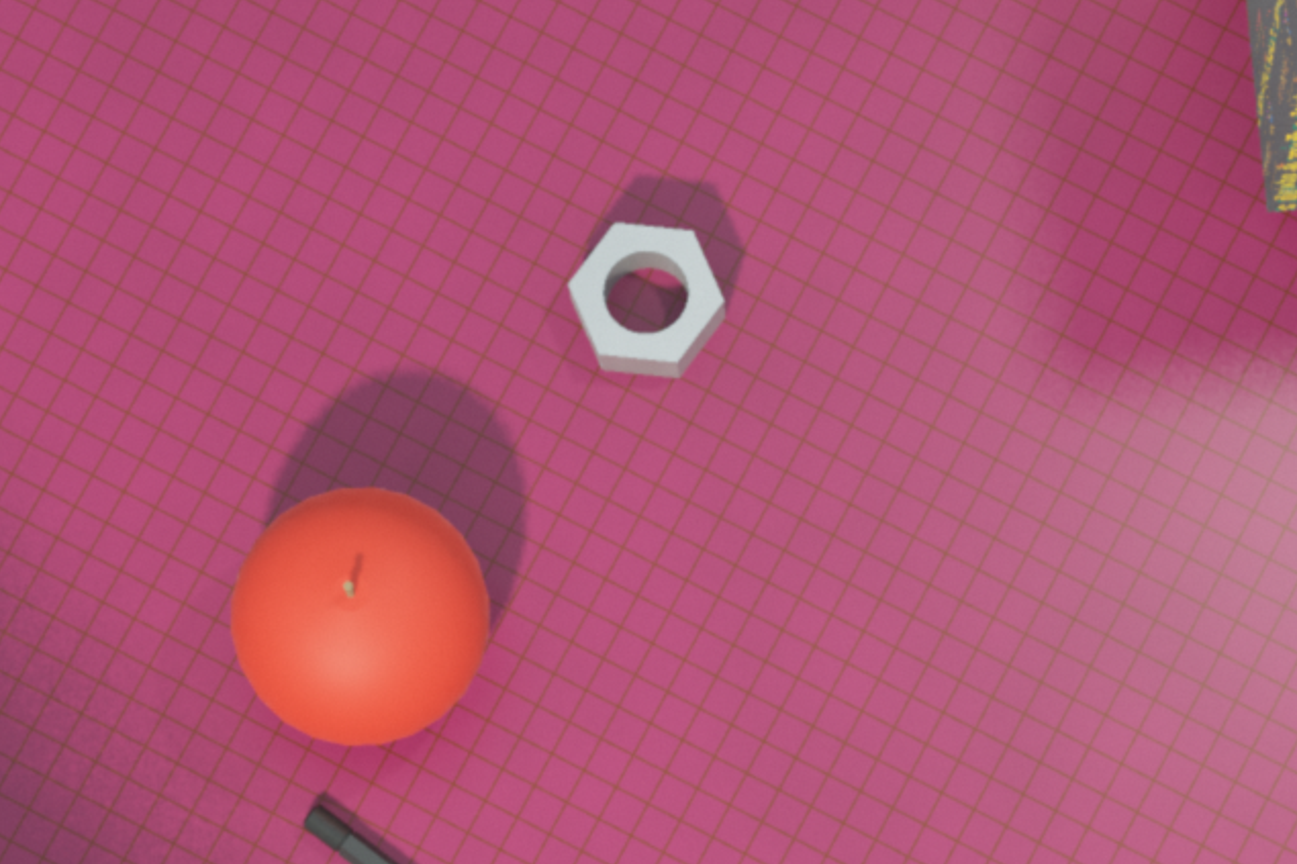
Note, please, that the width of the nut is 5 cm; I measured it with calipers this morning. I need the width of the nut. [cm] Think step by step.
True span = 5.0 cm (from the question)
There's nothing to calculate: the width is 5.0 cm.
